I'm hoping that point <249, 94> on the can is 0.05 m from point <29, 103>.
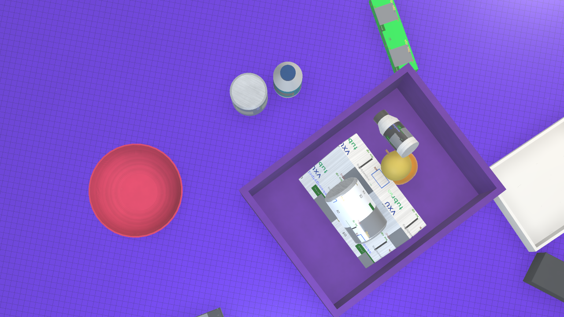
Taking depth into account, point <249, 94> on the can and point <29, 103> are 0.47 m apart.
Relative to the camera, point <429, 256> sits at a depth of 2.56 m.
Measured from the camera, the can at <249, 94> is 2.48 m away.
